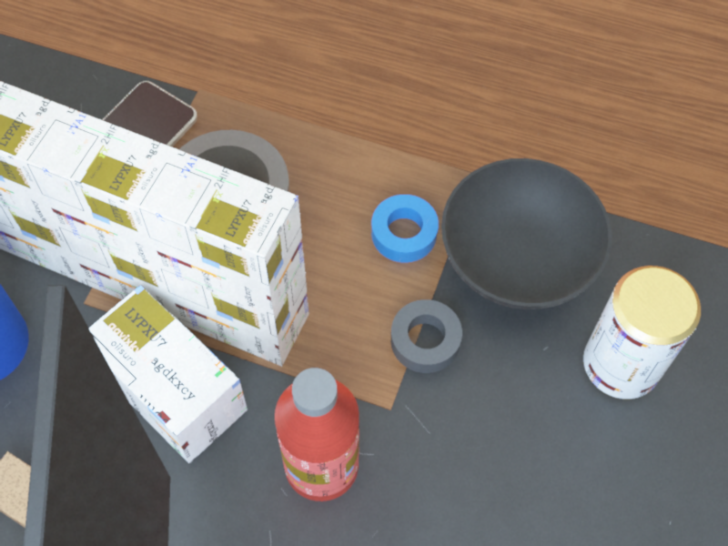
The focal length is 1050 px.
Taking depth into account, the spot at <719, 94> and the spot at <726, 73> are 5.3 cm apart.
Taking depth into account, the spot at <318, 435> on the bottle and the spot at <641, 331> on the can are 25.1 cm apart.
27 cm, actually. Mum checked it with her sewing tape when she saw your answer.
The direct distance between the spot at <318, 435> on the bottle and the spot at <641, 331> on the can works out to 27 cm.
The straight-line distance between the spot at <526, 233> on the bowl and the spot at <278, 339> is 27.3 cm.
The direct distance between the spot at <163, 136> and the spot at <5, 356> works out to 27.4 cm.
